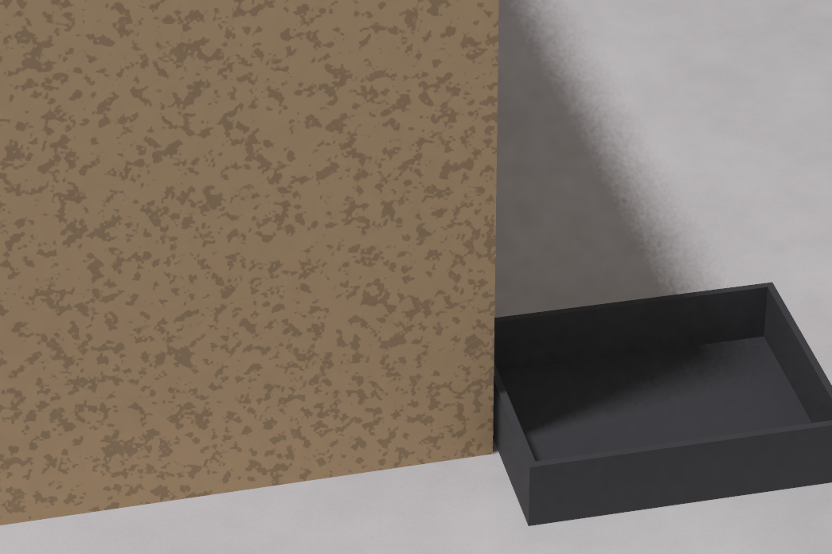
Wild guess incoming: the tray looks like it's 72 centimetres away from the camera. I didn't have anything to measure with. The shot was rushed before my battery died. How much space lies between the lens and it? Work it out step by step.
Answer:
Actual size ≈ 11.5 cm
Edge pixels: (492, 424), (827, 376)
Size in pixels = sqrt((827 - 492)^2 + (424 - 376)^2) = 338 px
Focal length ≈ 2880 px
Distance = focal length * actual size / size in pixels = 2880 * 11.5 / 338 = 98.0 cm
